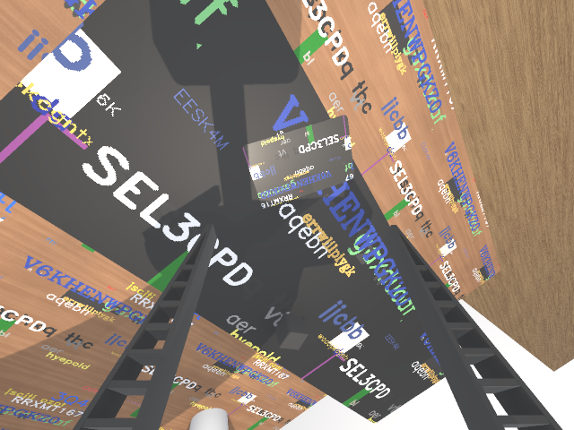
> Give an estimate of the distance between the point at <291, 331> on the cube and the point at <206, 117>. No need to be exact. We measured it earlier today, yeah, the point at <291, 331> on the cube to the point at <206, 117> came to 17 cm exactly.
17 cm
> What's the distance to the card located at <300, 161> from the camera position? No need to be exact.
14 cm
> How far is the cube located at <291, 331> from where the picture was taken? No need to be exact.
18 cm
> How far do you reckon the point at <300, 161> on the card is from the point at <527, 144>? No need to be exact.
137 cm
